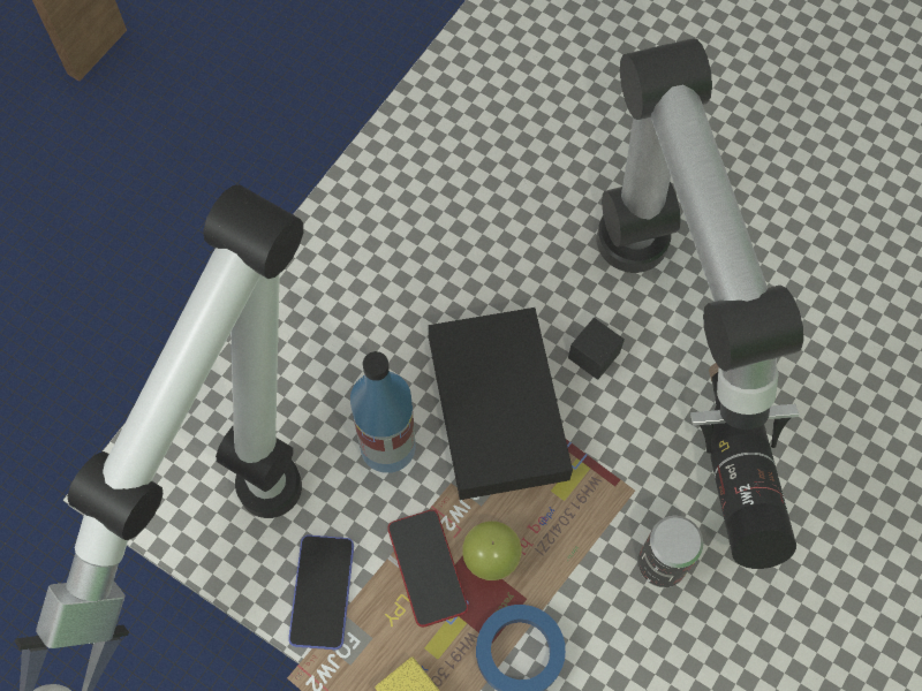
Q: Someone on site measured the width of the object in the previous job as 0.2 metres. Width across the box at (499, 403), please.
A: 0.15 metres
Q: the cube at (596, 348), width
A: 0.06 metres
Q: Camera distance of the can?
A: 1.54 metres
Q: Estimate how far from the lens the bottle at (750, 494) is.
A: 1.5 metres
